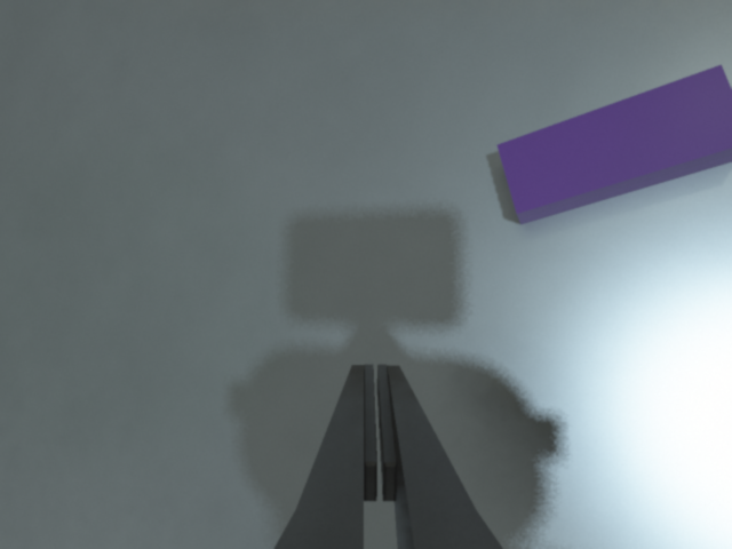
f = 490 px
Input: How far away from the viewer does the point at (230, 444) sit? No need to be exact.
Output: Its depth is about 0.22m.
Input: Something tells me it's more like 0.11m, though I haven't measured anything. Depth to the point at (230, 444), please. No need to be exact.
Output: About 0.22m from the camera.
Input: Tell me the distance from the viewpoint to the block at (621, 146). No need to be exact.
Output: The camera is 0.16m from the block at (621, 146).
